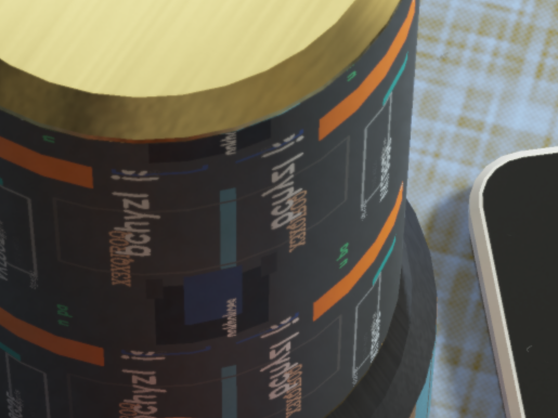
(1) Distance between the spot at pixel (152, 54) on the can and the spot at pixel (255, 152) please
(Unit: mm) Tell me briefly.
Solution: Looks like 20 millimetres.
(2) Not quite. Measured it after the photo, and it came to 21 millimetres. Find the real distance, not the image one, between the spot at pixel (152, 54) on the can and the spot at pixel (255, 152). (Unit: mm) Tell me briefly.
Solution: Straight line: 21 millimetres.
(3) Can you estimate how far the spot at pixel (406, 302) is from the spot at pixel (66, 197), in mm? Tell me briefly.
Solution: Straight line: 112 millimetres.
